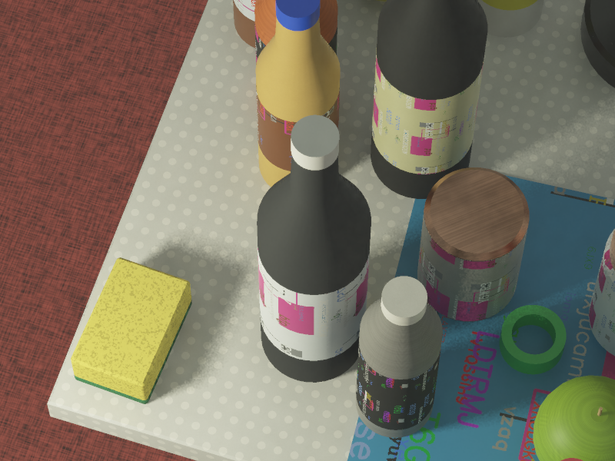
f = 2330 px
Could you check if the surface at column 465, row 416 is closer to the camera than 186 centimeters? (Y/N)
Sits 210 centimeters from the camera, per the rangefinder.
N
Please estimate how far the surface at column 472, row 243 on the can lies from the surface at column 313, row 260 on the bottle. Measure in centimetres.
19 centimeters
